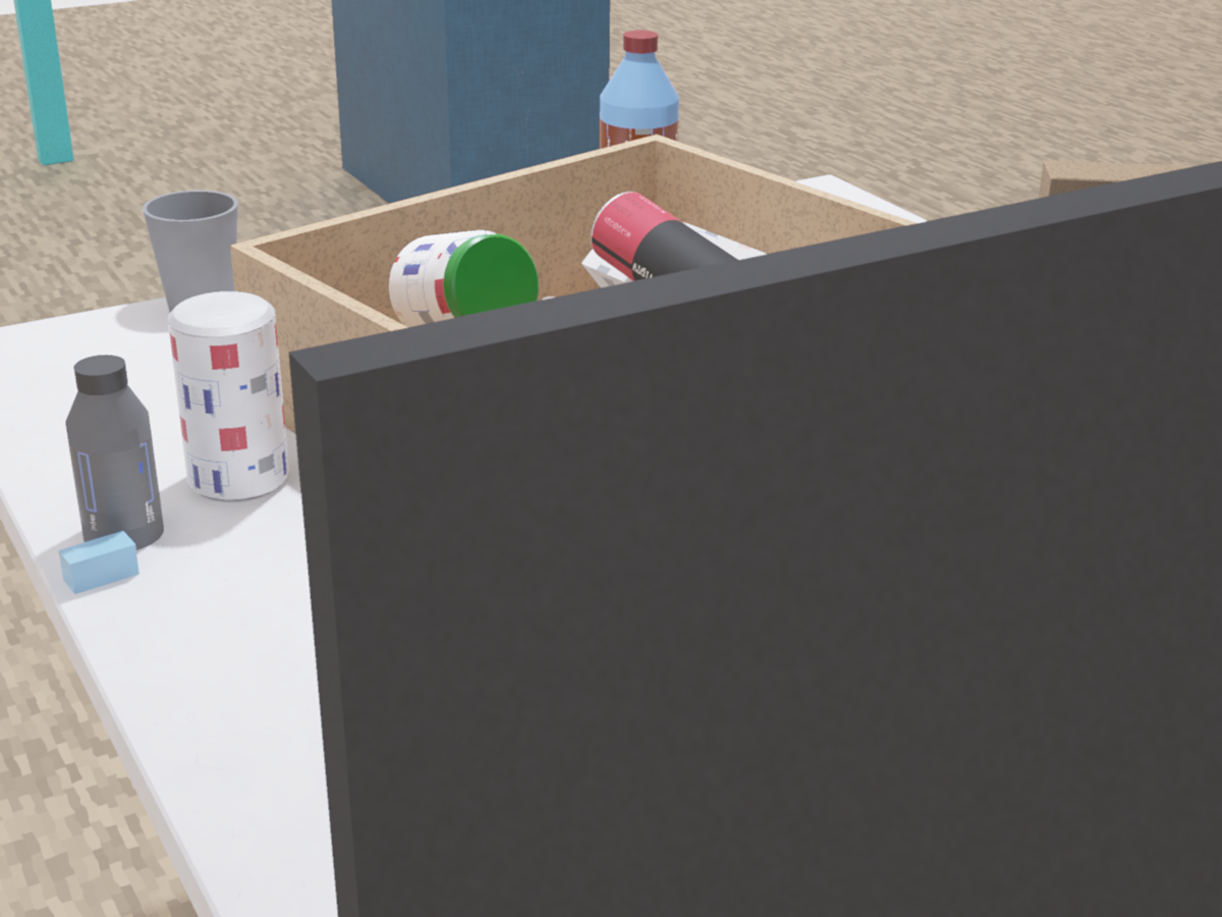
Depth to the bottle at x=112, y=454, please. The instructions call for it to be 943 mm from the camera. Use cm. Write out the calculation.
Physical size ≈ 10.7 cm
Opposite edges: (98, 354), (122, 530)
Size in the image = √((122 − 98)² + (530 − 354)²) = 178 px
Focal length ≈ 1700 px
Distance = focal length × physical size ÷ size in the image = 1700 × 10.7 ÷ 178 = 102.2 cm
